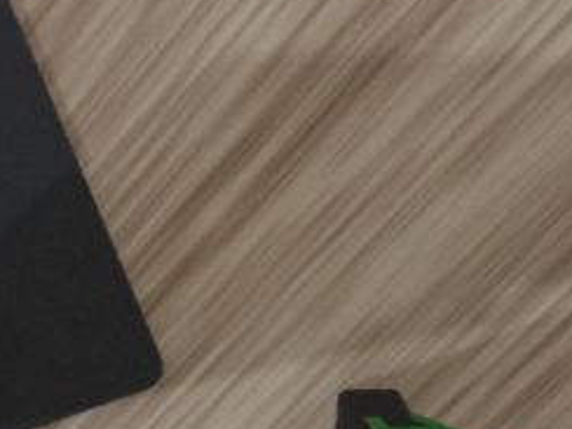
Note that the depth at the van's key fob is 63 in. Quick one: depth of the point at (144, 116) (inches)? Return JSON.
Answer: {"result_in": 4.2}
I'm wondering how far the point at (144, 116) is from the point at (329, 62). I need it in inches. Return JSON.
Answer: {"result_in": 0.9}
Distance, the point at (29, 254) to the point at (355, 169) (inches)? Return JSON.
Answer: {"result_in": 1.6}
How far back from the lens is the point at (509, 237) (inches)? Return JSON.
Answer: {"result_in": 4.6}
